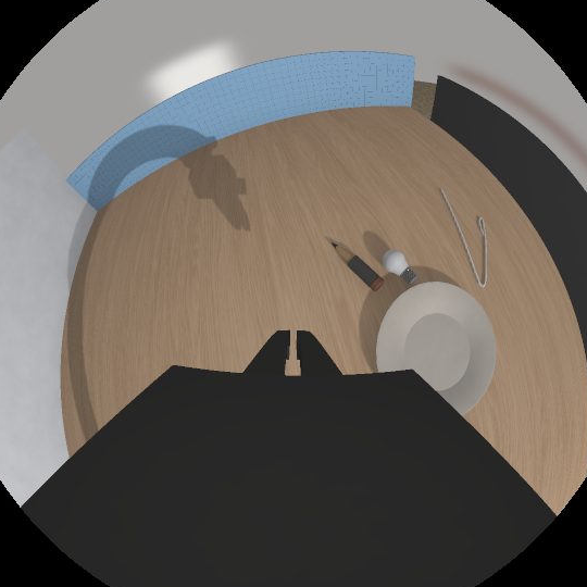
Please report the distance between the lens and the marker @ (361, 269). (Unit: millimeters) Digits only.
251
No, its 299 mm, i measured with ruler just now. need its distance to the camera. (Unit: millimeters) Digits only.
299
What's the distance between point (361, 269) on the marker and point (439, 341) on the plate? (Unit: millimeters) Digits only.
158
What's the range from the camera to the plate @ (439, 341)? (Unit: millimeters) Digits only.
254
